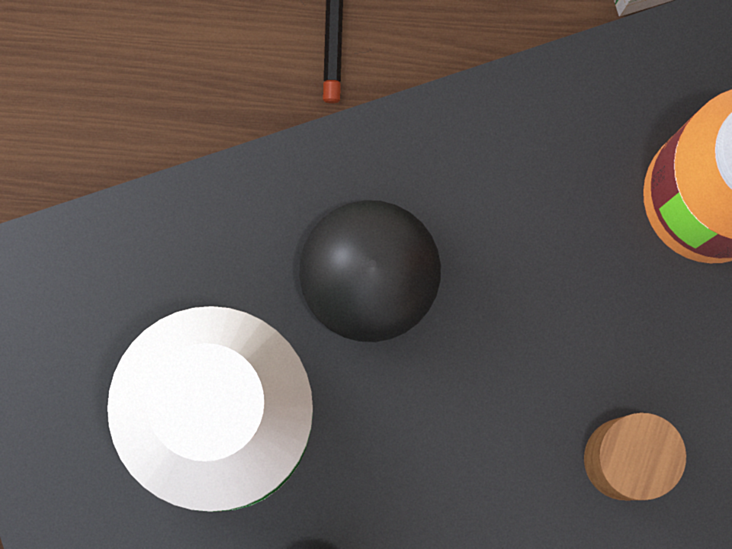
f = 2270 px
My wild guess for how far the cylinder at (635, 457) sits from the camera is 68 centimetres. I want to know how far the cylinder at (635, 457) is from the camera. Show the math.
True size ≈ 2.5 cm
Endpoints: (635, 414), (635, 499)
Size in pixels = 499 - 414 = 85 px
Depth = focal length · true size / size in pixels = 2270 · 2.5 / 85 = 66.8 cm
